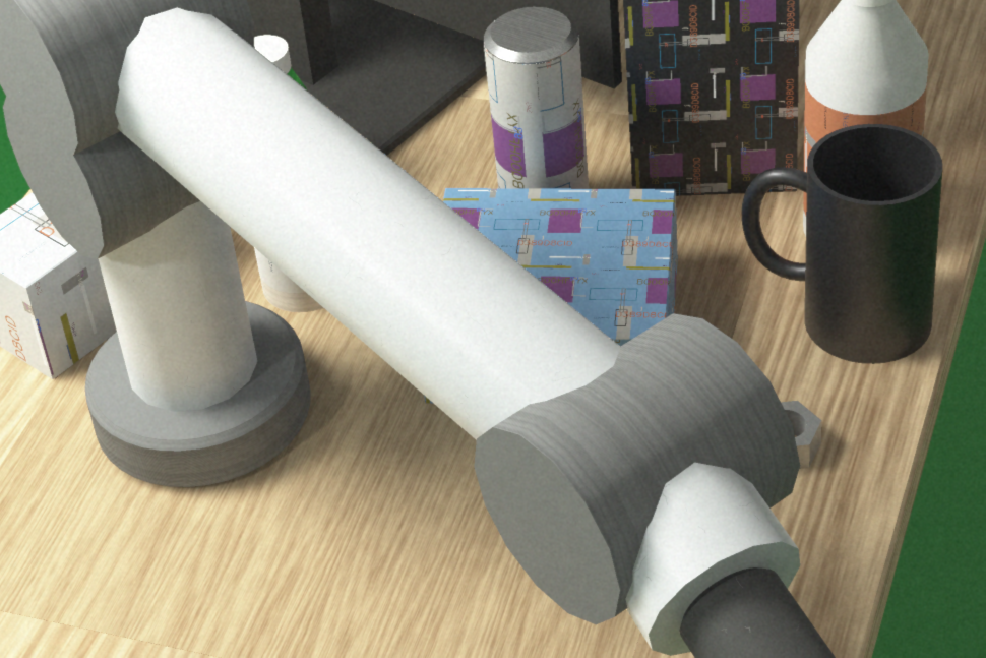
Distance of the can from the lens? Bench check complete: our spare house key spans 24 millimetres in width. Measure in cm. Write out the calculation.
Actual size ≈ 5.2 cm
Opposite edges: (490, 102), (582, 96)
Size in the image = √((582 - 490)² + (102 - 96)²) = 92 px
Focal length ≈ 2080 px
Distance from the camera = focal length × actual size / size in the image = 2080 × 5.2 / 92 = 117.6 cm
